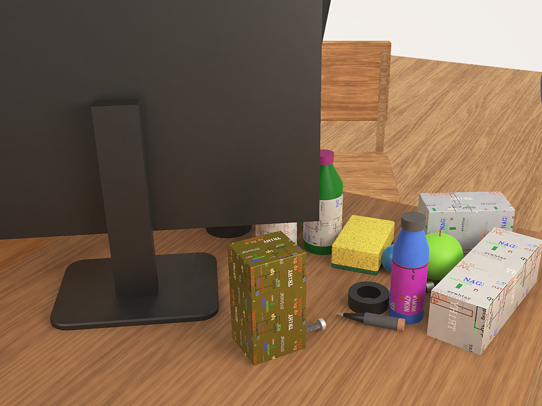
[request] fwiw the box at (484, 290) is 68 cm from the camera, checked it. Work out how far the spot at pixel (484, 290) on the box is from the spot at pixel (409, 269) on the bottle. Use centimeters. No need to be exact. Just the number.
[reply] 7
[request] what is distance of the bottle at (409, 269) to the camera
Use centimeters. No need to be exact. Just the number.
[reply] 70
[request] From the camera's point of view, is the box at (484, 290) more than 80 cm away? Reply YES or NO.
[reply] NO
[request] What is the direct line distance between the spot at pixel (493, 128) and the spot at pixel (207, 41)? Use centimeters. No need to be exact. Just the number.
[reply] 280
